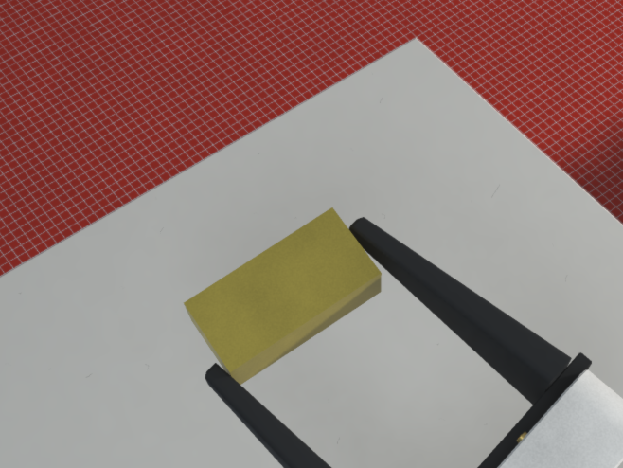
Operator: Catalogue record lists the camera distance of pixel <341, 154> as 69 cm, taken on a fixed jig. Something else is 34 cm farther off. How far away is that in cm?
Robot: 103 cm
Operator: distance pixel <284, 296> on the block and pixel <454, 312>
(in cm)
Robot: approx. 6.5 cm
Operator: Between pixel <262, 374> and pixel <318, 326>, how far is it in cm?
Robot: approx. 14.9 cm
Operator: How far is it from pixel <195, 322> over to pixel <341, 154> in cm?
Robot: approx. 25 cm
